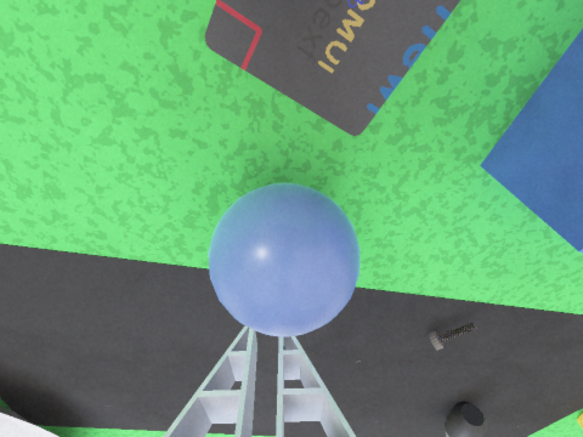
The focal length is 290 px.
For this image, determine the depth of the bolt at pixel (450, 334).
Depth: 16 centimeters.
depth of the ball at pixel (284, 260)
7.2 centimeters or so.
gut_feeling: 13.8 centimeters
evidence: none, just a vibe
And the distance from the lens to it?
The camera is 7.2 centimeters from the ball at pixel (284, 260).
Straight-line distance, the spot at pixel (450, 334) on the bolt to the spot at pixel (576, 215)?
Just about 11.2 centimeters.
